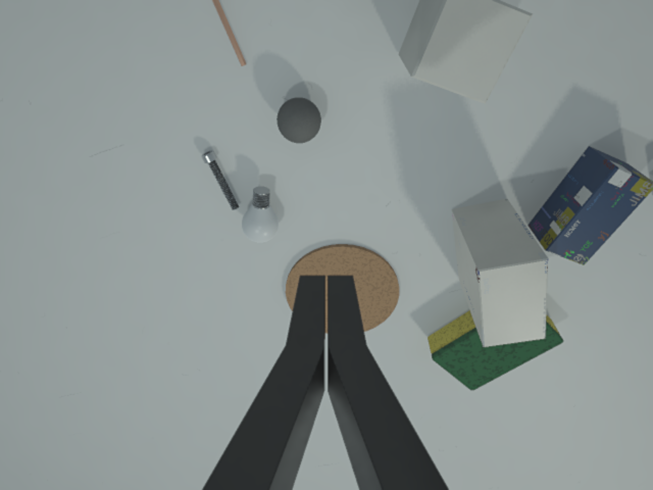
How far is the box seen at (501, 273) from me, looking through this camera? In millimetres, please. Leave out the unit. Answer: 251
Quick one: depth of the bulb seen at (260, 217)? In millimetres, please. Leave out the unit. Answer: 297
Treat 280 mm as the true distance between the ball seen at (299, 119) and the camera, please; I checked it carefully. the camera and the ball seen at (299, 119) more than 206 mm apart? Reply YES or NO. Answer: YES.
